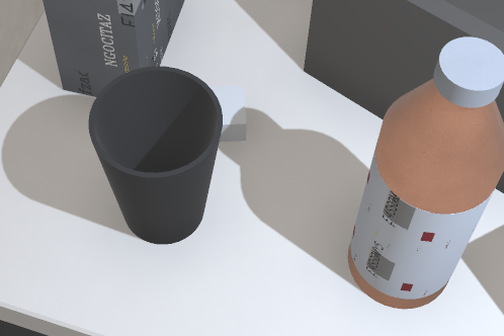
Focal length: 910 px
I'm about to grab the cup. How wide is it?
Around 7 centimeters, I'd say.
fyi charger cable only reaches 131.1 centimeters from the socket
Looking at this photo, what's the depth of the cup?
It's roughly 57.1 centimeters from the lens.
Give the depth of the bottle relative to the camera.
Close to 43.2 centimeters.
